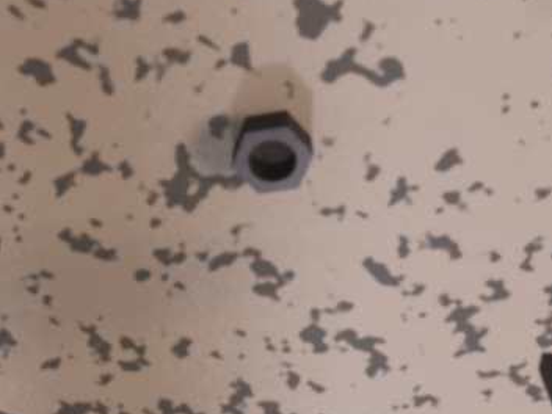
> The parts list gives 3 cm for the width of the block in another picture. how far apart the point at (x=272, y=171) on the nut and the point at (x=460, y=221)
3.9 cm
